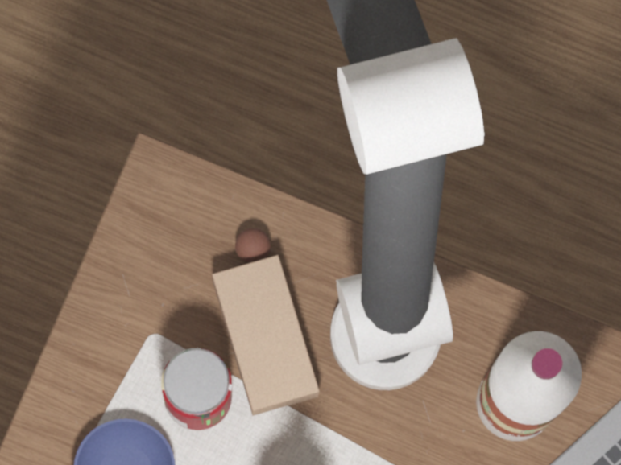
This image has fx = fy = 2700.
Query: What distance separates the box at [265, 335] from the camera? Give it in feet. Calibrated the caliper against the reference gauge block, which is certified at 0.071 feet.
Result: 9.8
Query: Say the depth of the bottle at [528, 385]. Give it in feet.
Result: 9
